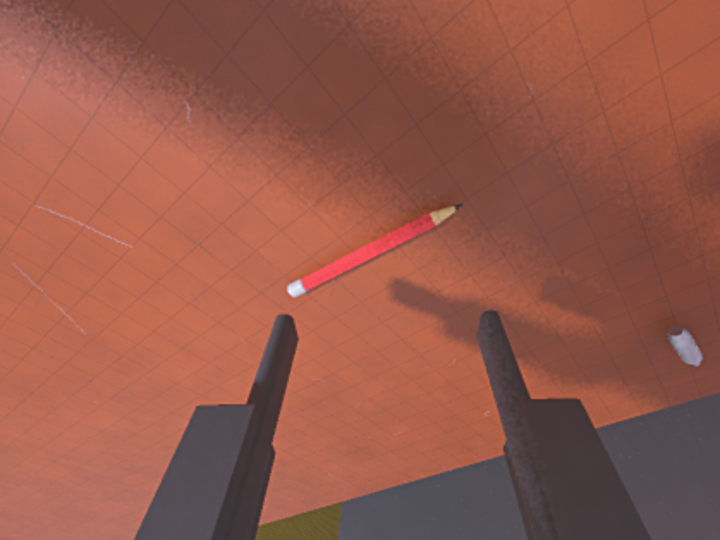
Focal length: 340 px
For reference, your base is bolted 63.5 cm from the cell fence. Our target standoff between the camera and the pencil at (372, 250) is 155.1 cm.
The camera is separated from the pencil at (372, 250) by 18.7 cm.
